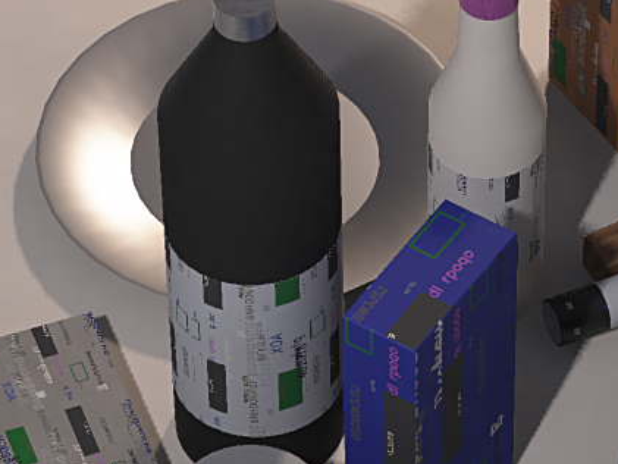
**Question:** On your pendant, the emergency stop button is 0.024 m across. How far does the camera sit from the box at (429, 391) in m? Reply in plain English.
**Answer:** The range from the camera to the box at (429, 391) is 2.4 m.

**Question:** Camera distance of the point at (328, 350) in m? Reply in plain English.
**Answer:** Measured from the camera, the point at (328, 350) is 2.49 m away.

